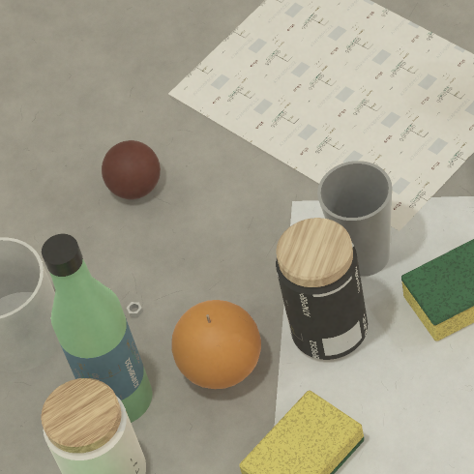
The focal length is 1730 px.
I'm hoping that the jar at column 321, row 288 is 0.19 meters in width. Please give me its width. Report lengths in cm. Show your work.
Distance from the camera ~ 146.8 cm
Opposite edges: (282, 295), (360, 282)
Span in the image = sqrt((360 - 282)**2 + (295 - 282)**2) = 79 px
Real span = distance from the camera * span in the image / focal length = 146.8 * 79 / 1730 = 6.7 cm
